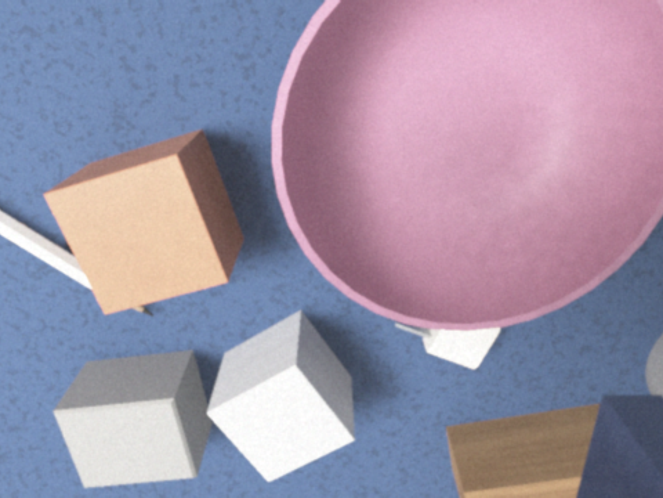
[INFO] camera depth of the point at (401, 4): 18.5 cm.
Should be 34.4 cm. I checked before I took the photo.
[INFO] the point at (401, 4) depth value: 34.4 cm.
